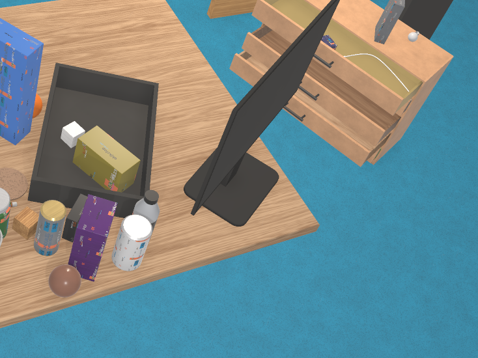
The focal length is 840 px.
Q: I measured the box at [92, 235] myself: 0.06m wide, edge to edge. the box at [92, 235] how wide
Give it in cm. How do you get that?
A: Actual span ~ 6.0 cm (your figure)
There's nothing to calculate: the width is 6.0 cm.
